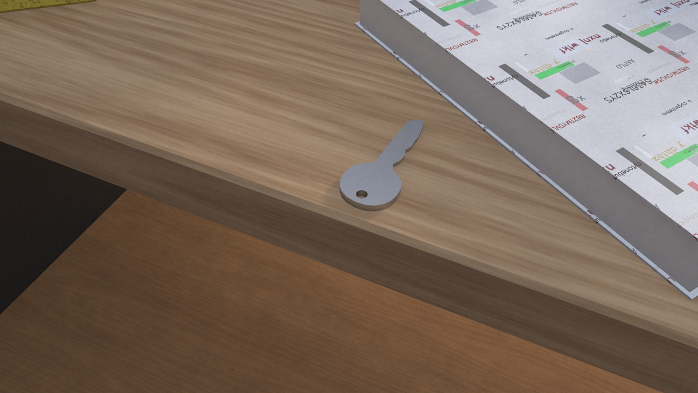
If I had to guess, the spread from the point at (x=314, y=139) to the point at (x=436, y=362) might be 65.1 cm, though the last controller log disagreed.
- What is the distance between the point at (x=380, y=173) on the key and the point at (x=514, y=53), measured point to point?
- Looks like 7.4 cm.
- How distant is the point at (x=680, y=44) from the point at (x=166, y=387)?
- The distance is about 92.3 cm.
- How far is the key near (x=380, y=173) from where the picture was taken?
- Estimated at 23.1 cm.
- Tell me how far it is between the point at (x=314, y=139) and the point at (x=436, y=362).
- About 86.5 cm, straight-line.
